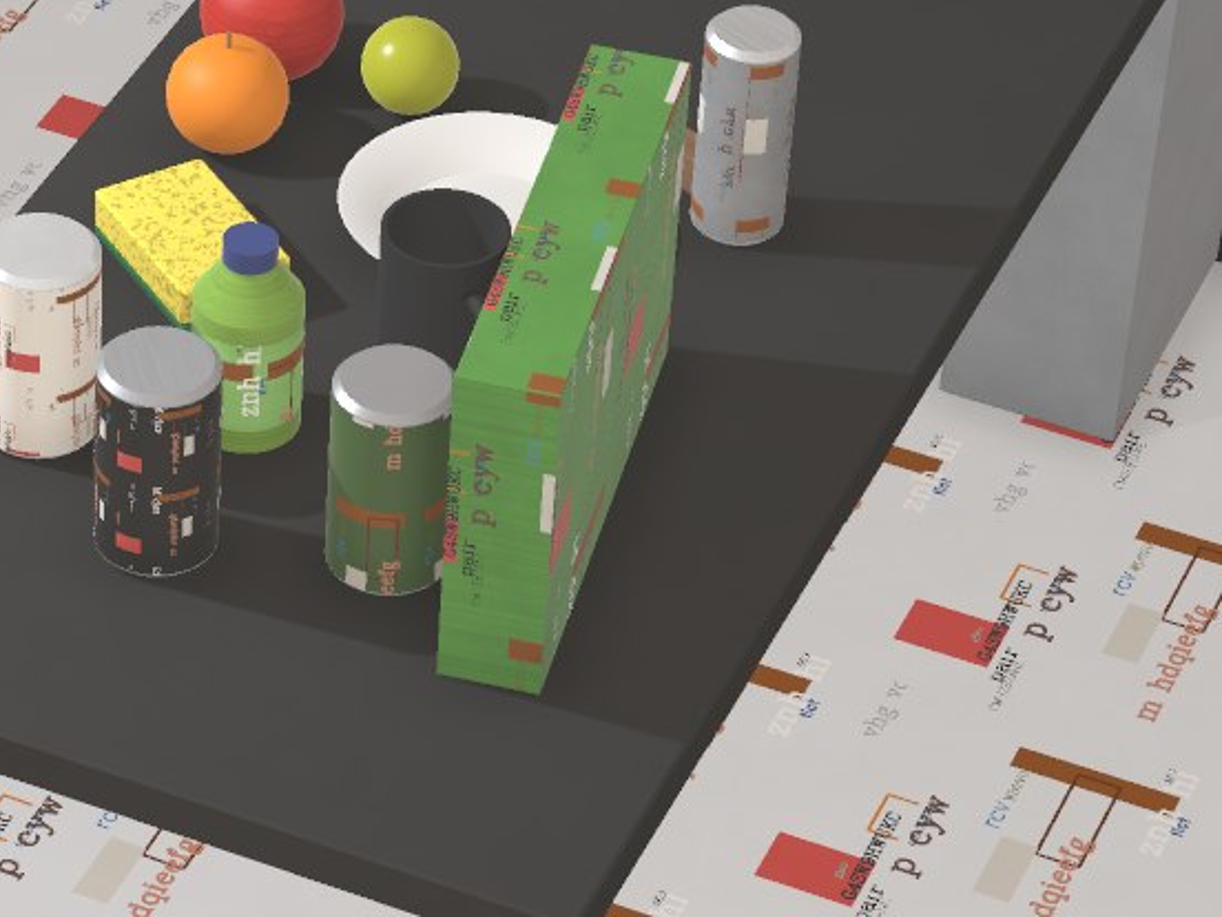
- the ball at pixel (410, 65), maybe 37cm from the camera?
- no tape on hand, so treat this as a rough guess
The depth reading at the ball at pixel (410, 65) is 347cm.
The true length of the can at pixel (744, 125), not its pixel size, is 14cm.
